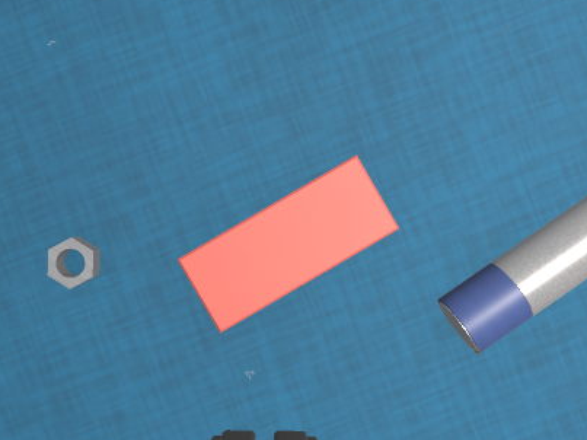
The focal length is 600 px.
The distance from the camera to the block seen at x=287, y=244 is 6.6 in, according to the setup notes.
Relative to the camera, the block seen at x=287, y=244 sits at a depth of 6.6 in.
